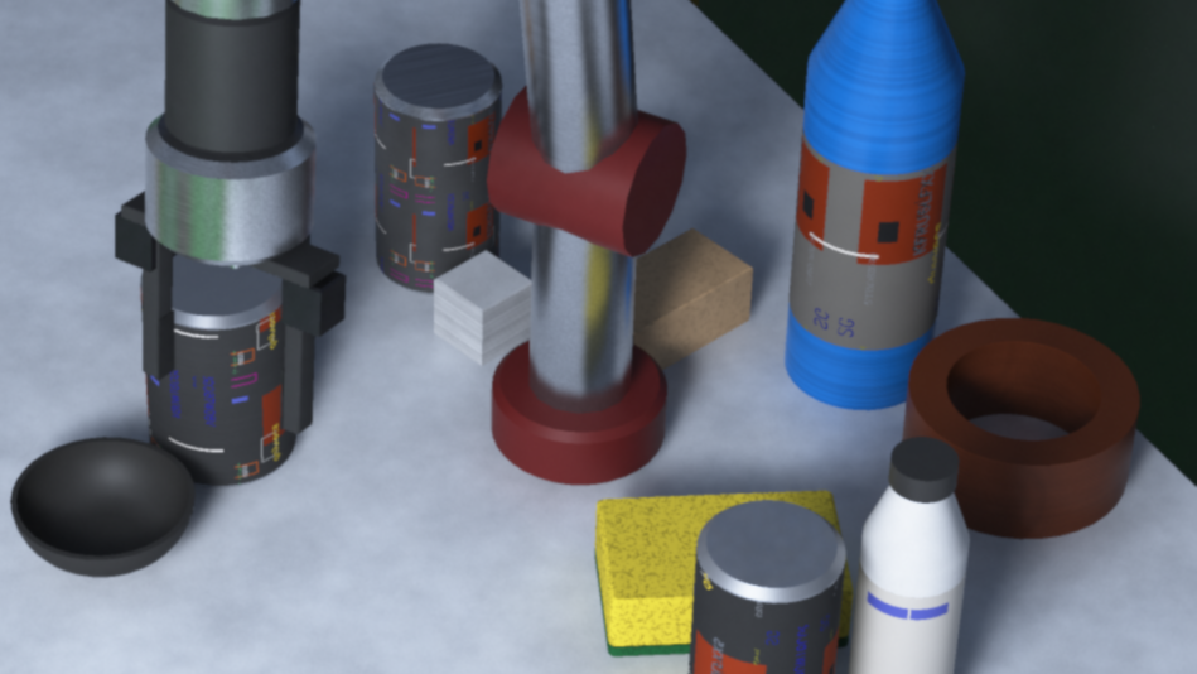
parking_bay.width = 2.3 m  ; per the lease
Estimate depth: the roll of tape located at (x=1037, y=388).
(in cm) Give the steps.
Real span ≈ 11.1 cm
Endpoints: (904, 415), (1132, 441)
Span in pixels = √((1132 − 904)² + (441 − 415)²) = 229 px
Focal length ≈ 3780 px
Depth = focal length × real span / span in pixels = 3780 × 11.1 / 229 = 183.2 cm
